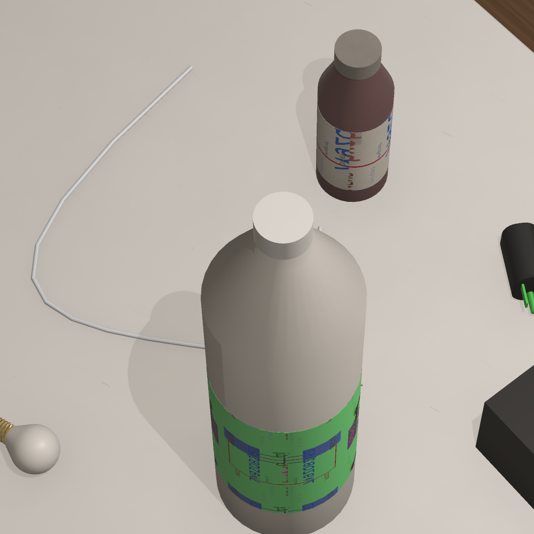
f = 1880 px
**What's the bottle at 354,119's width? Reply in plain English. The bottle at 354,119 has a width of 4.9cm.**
In reality, the bottle at 354,119 is 4.9cm wide.

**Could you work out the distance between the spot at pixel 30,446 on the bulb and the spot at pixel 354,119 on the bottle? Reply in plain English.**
Going straight from the spot at pixel 30,446 on the bulb to the spot at pixel 354,119 on the bottle covers 29.4cm.

